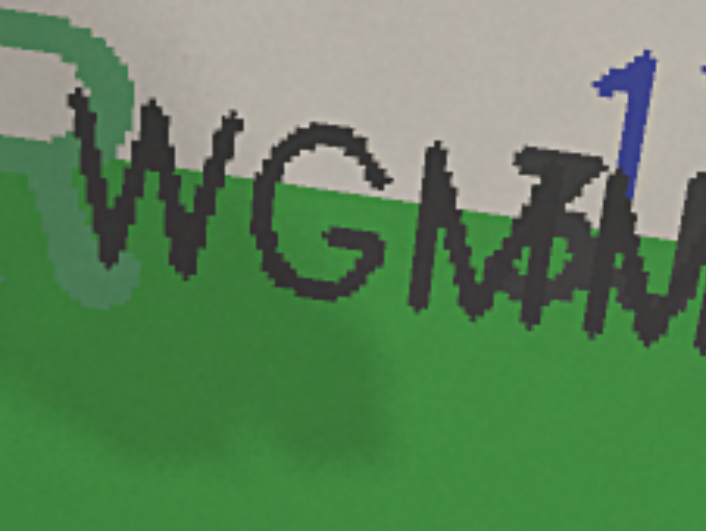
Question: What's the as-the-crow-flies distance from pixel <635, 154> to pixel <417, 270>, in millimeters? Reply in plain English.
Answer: About 20 millimeters, straight-line.

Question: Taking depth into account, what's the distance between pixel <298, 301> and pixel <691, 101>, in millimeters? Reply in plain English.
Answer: Around 37 millimeters, point to point.

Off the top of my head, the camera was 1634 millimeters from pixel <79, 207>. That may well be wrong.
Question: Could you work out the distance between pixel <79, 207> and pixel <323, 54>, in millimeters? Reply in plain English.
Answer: approx 24 millimeters

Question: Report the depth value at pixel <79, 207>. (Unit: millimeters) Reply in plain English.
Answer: The camera is 112 millimeters from pixel <79, 207>.

